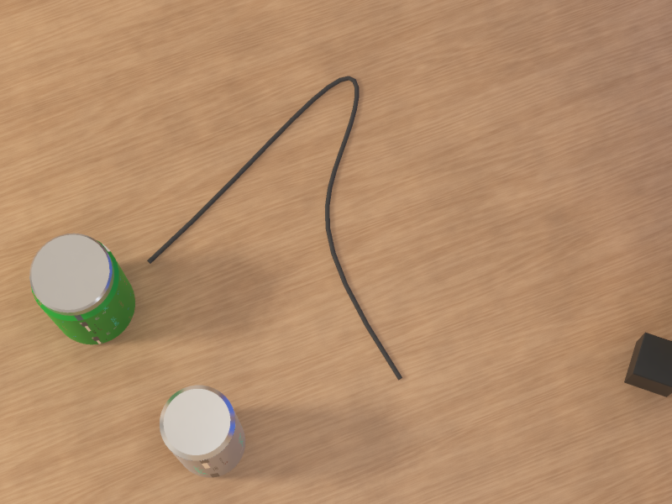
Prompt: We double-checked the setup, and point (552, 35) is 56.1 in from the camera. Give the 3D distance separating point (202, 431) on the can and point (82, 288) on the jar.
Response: Roughly 7 in.

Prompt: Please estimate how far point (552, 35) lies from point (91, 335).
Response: Roughly 23.2 in.

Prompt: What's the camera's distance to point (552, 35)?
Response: 56.1 in.

